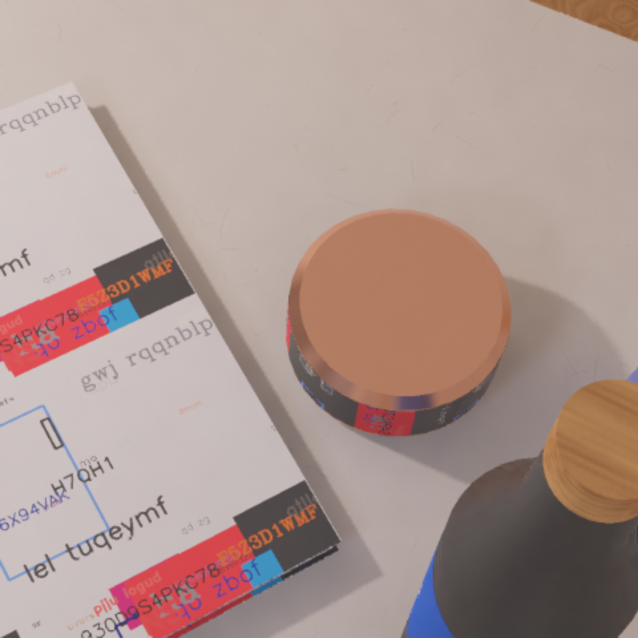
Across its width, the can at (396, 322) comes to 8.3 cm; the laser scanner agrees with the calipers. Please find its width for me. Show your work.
Actual size ≈ 8.3 cm (your figure)
Answer: 8.3 cm
